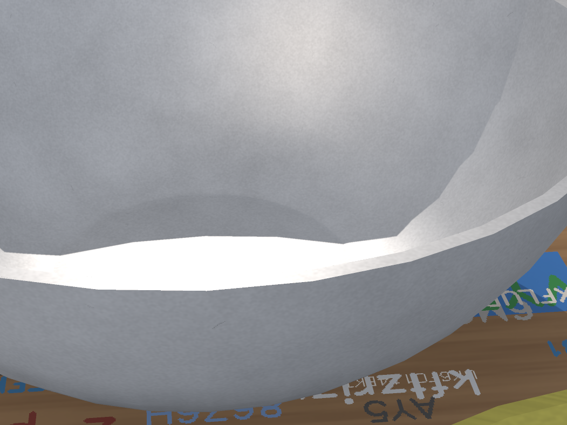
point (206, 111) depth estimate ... 13 inches
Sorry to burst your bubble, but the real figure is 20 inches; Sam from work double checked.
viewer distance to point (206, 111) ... 20 inches
